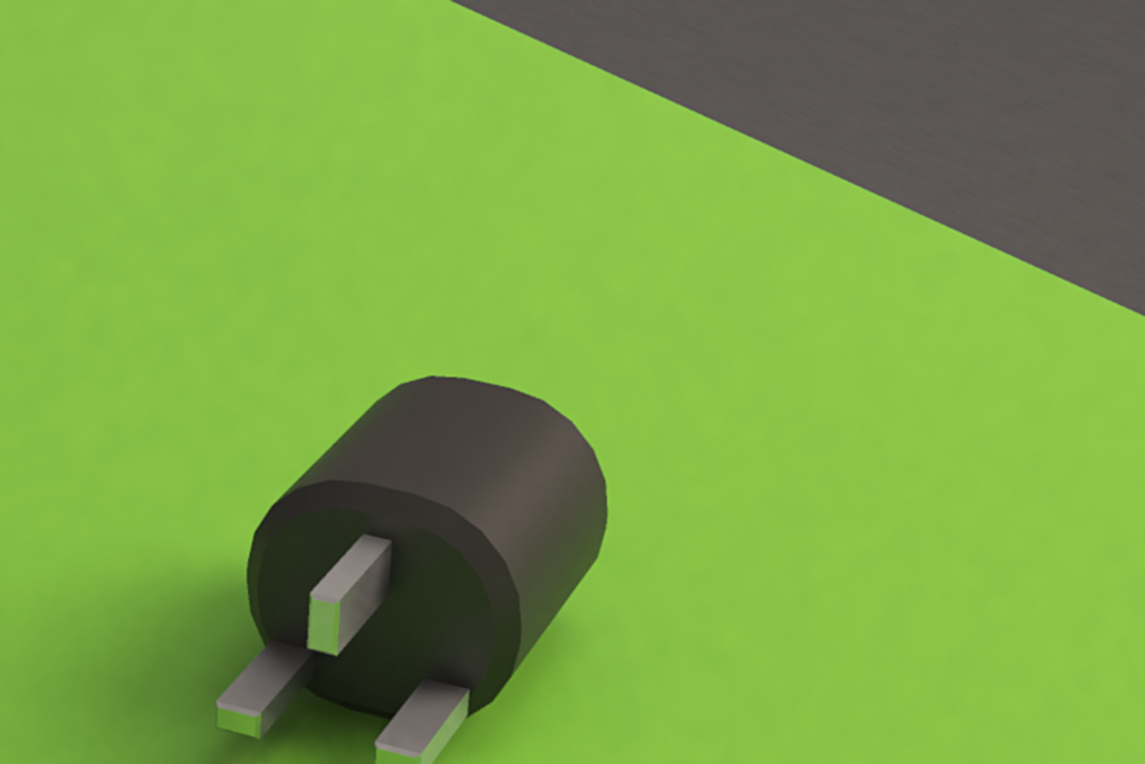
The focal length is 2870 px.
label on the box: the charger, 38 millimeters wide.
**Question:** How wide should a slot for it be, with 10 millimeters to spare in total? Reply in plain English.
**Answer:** It works out to 48 millimeters.

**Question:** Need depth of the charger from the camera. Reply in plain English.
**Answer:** 370 millimeters from the camera.

